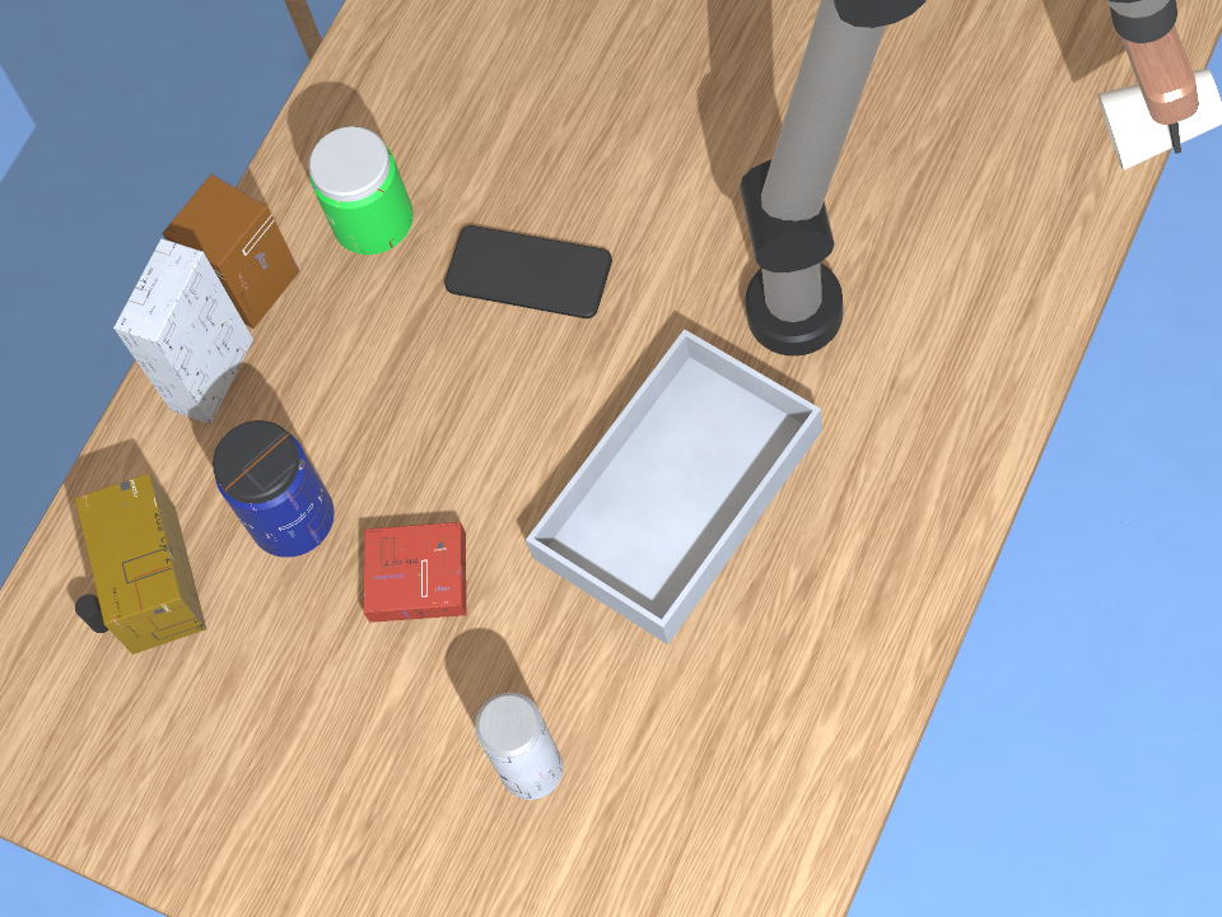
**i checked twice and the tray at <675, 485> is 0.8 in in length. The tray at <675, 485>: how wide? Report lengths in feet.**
Approx. 0.5 ft

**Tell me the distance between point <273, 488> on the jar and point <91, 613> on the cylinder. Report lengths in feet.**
Approx. 0.7 ft

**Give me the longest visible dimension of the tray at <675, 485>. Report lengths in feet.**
I think there's been a mix-up: it looks like 0.8 ft, not 0.8 in.

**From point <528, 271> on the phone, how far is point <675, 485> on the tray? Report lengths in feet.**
Approx. 0.8 ft

